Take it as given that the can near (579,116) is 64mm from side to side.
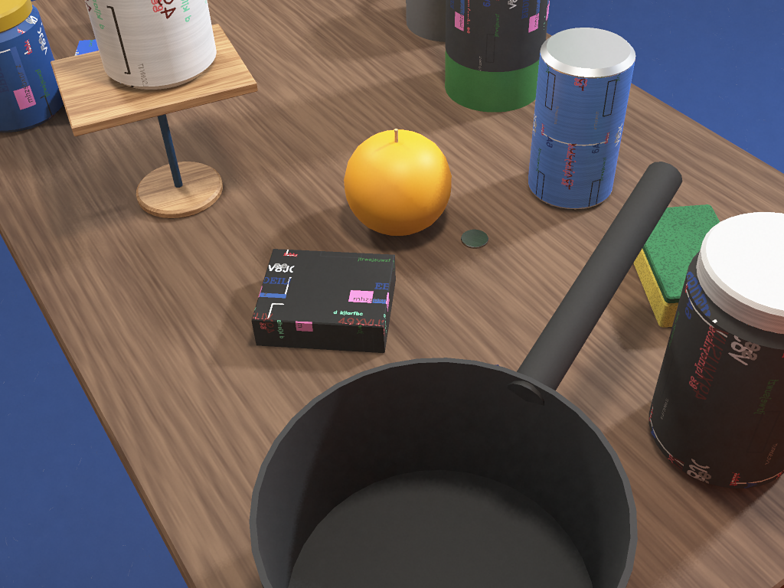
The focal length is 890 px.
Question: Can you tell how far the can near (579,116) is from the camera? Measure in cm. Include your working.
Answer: True size = 6.4 cm (given)
Opposite edges: (534, 111), (623, 125)
Apparent size = sqrt((623 - 534)^2 + (125 - 111)^2) = 90 px
Depth = focal length * true size / apparent size = 890 * 6.4 / 90 = 63.3 cm
